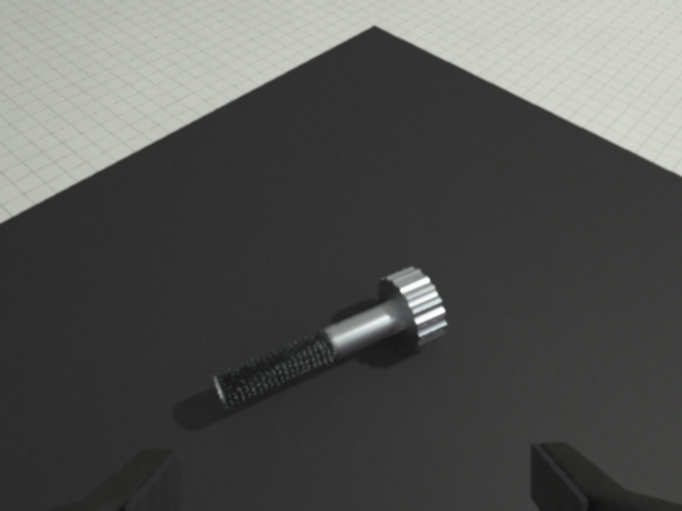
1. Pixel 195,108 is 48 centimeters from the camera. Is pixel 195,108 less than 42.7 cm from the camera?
No
